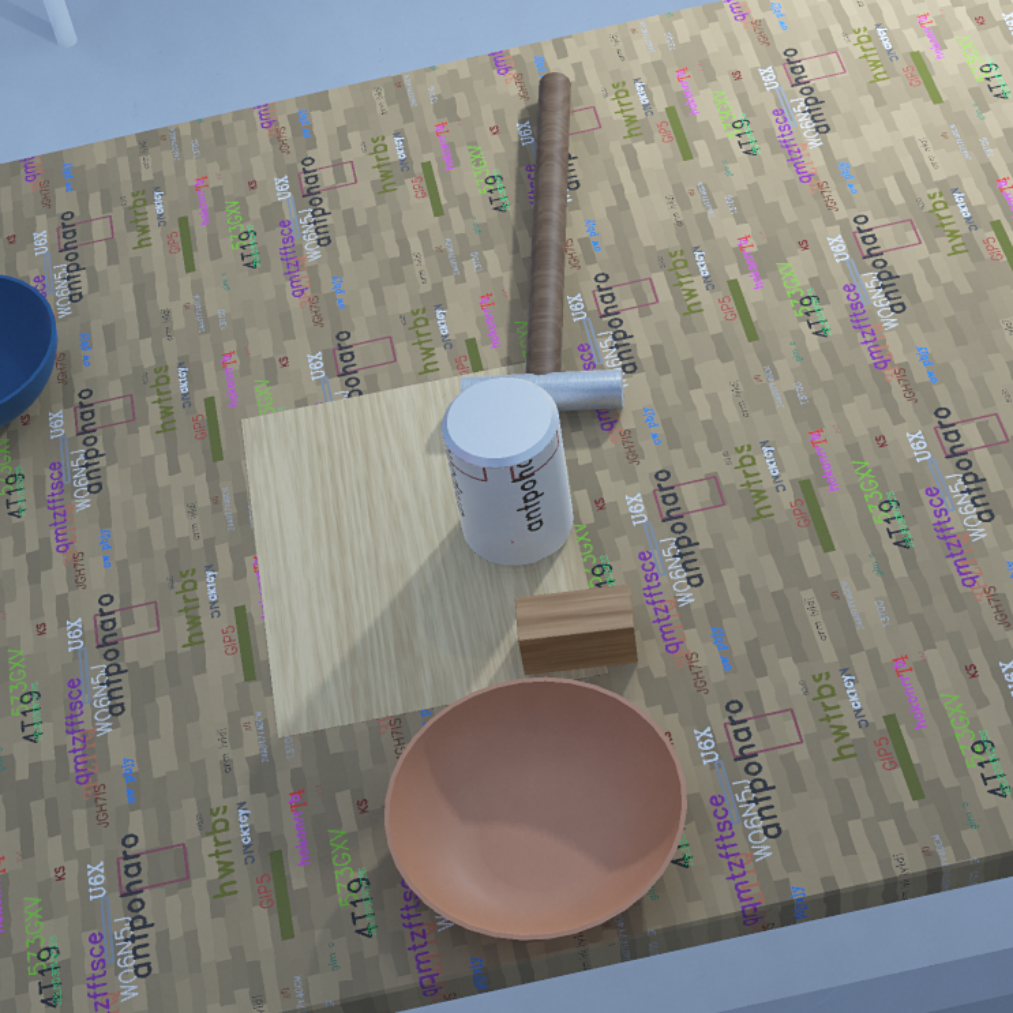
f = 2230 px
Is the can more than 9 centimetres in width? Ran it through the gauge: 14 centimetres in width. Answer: Yep
